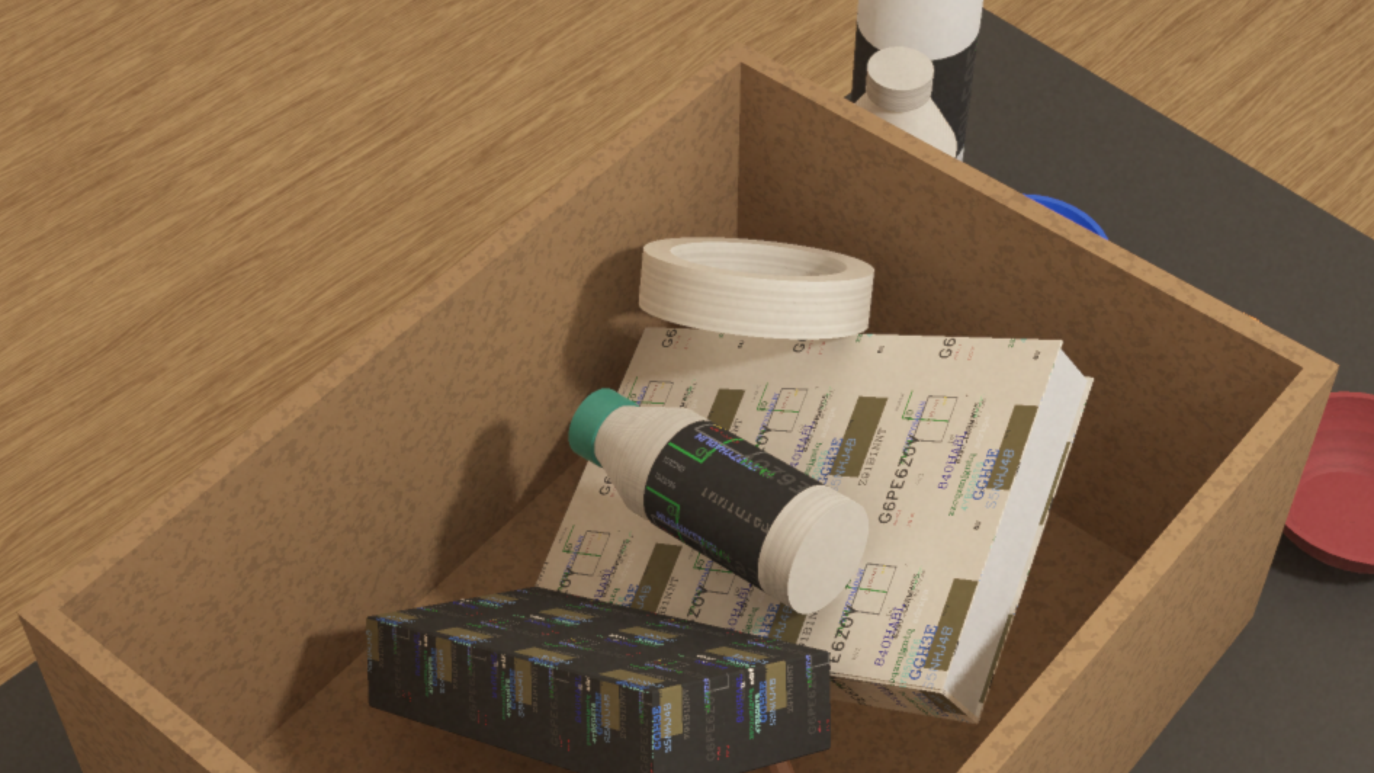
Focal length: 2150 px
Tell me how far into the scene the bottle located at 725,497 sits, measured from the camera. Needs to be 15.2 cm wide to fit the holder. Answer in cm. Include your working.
True span ~ 4.6 cm
Edge pixels: (684, 542), (746, 440)
Apparent span = sqrt((746 - 684)**2 + (542 - 440)**2) = 119 px
Distance = focal length * true span / apparent span = 2150 * 4.6 / 119 = 83.1 cm
